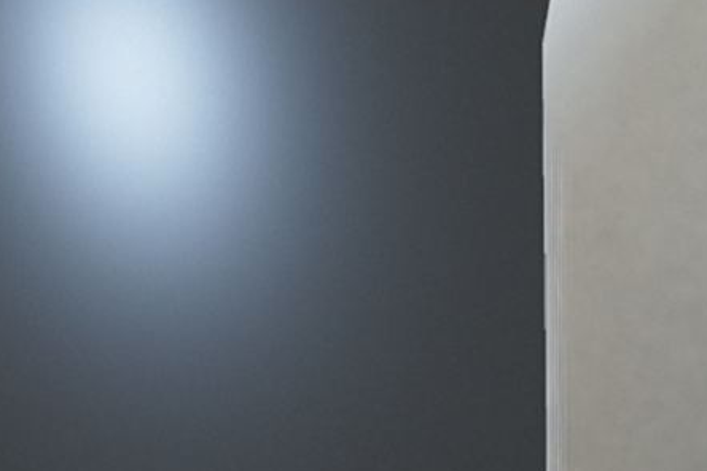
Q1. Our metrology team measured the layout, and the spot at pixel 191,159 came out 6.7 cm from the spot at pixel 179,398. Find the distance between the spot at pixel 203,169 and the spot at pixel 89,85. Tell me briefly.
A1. Straight line: 4.1 cm.

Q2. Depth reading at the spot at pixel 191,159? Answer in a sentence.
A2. That's 42.2 cm.

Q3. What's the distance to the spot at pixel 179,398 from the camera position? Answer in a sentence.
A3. The depth is 37.7 cm.

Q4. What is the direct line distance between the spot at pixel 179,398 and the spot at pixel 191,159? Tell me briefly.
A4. Straight line: 6.7 cm.

